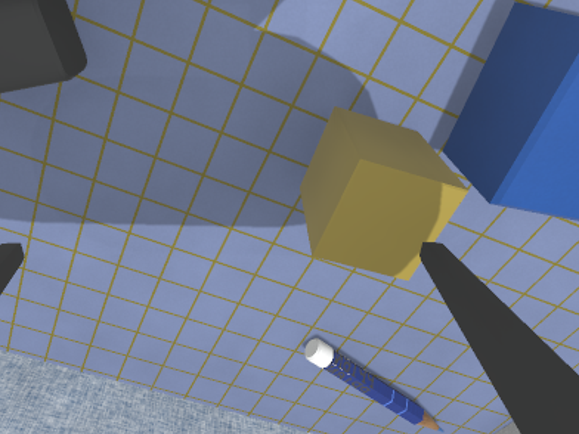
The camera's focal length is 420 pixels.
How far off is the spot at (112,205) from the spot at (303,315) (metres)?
0.093 meters
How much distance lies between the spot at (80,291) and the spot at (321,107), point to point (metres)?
0.125 meters
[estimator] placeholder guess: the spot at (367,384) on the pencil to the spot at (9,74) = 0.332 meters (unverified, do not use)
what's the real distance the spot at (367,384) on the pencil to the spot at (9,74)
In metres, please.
0.185 meters
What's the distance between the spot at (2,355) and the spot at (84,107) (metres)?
0.499 meters
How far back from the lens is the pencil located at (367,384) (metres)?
0.201 meters
